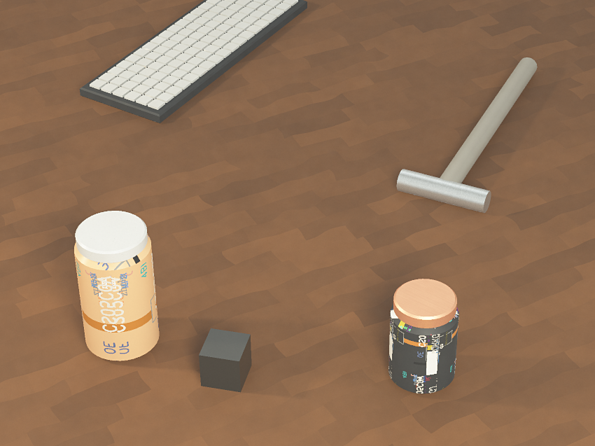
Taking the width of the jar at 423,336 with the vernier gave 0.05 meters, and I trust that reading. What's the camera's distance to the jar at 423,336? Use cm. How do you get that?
Real span = 5.0 cm (given)
Edges: (389, 333), (456, 338)
Span in the image = sqrt((456 - 389)^2 + (338 - 333)^2) = 67 px
Focal length ≈ 1490 px
Distance from the camera = focal length * real span / span in the image = 1490 * 5.0 / 67 = 111.2 cm
